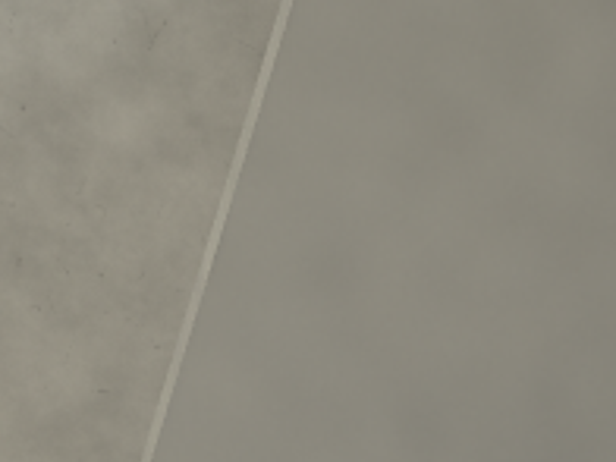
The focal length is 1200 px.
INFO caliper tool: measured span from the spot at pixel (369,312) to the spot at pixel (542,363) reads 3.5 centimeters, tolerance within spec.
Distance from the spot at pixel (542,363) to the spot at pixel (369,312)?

3.5 centimeters

